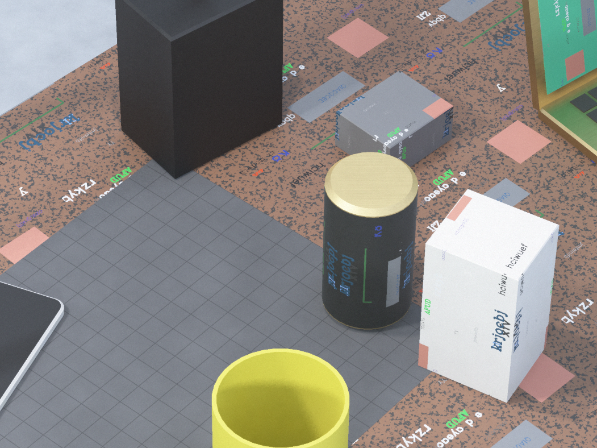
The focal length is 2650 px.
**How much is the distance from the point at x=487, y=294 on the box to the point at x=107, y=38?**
1.35m or so.

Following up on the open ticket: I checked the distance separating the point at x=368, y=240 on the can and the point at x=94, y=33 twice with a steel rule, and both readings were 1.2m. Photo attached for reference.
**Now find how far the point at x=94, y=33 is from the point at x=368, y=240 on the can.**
1.2m, as you mentioned.

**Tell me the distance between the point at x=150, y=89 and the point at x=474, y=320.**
0.31m

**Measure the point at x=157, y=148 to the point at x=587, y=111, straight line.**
0.31m

